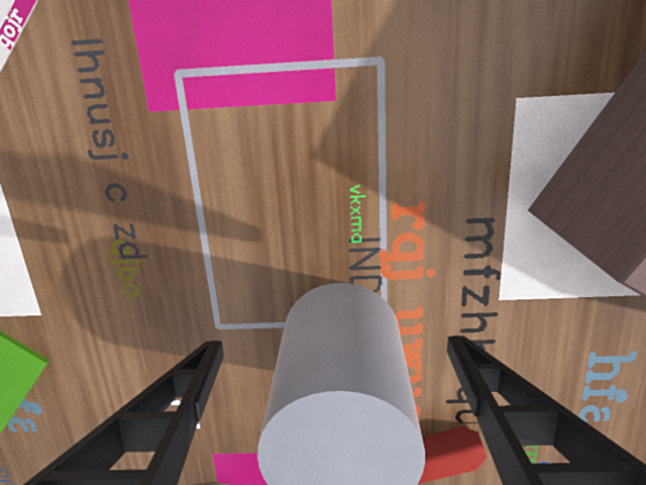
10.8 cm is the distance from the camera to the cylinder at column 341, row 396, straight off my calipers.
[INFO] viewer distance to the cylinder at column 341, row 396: 10.8 cm
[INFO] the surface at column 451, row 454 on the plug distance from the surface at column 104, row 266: 14.2 cm
